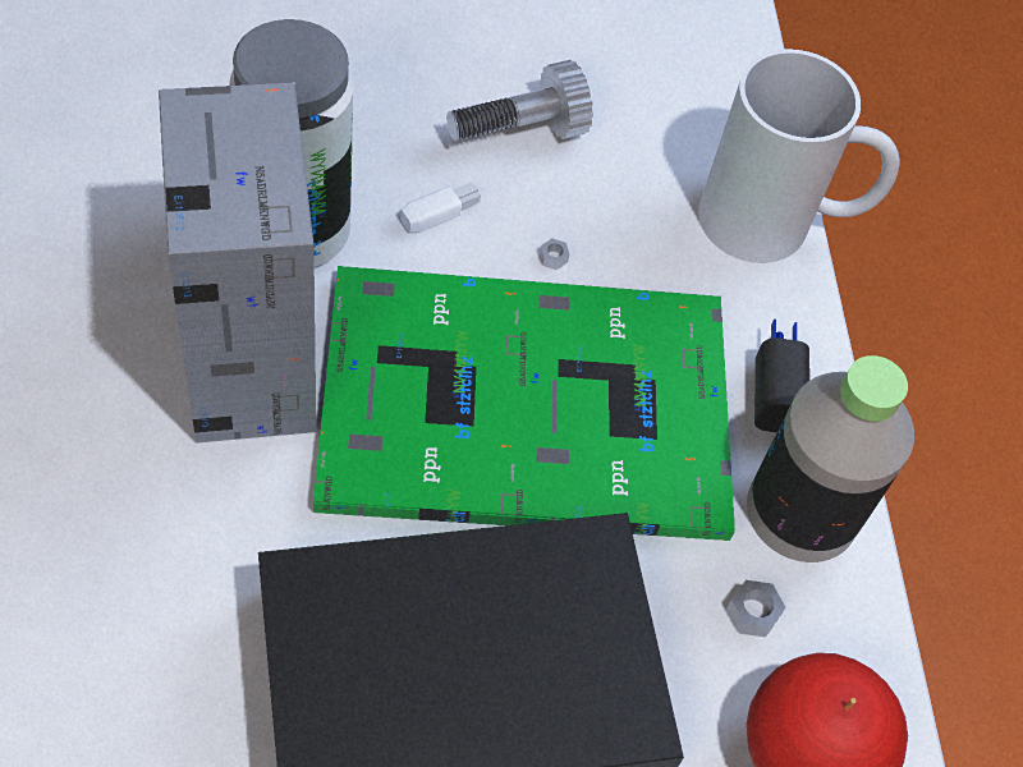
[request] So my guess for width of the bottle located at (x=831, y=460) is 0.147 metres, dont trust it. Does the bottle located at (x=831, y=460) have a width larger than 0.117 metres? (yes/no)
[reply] No
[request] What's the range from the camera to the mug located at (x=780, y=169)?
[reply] Close to 0.874 metres.
